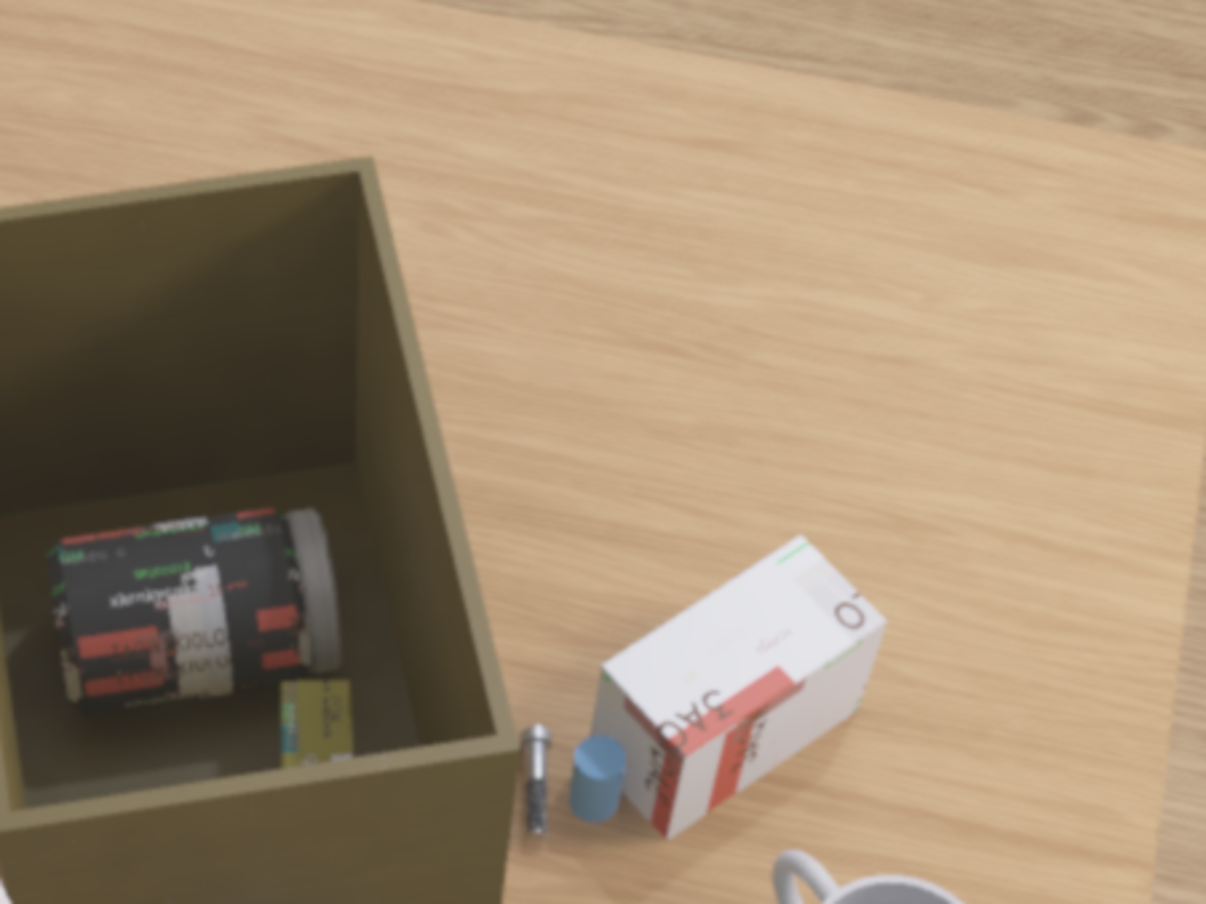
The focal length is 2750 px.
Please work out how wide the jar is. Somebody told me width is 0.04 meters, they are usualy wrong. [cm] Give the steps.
Distance: about 125.4 cm
Endpoints: (183, 523), (210, 695)
Size in pixels = sqrt((210 - 183)^2 + (695 - 523)^2) = 174 px
Actual size = distance * size in pixels / focal length = 125.4 * 174 / 2750 = 7.9 cm
